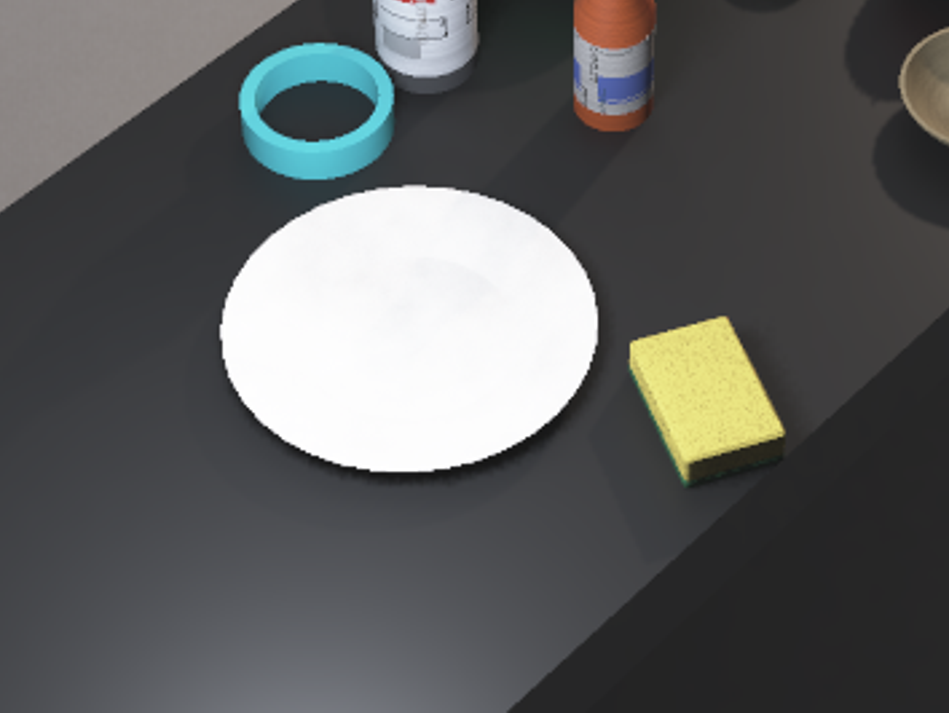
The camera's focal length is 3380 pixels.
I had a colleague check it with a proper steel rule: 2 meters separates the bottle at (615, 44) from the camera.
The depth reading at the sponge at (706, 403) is 1.87 meters.
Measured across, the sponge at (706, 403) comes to 0.06 meters.
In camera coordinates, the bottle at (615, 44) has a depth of 2 meters.
